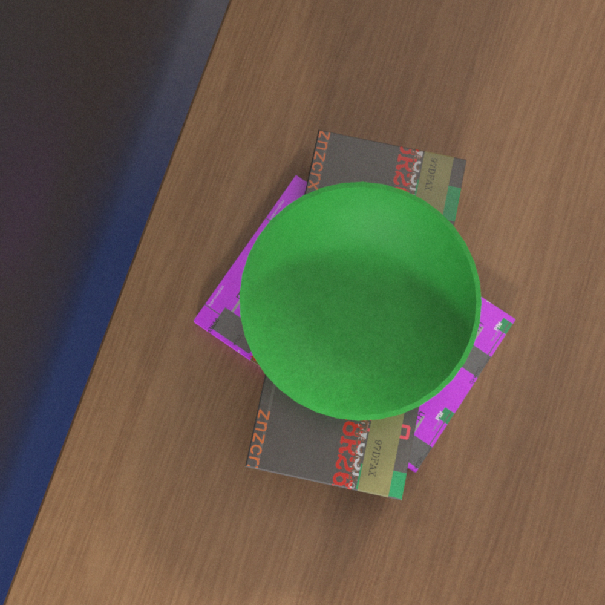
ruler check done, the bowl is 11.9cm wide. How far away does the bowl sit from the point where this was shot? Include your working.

Actual span: about 11.9 cm, as given
Edge pixels: (275, 216), (445, 386)
Apparent span = sqrt((445 - 275)^2 + (386 - 216)^2) = 240 px
Focal length: about 1000 px
Depth = focal length * actual span / apparent span = 1000 * 11.9 / 240 = 49.6 cm
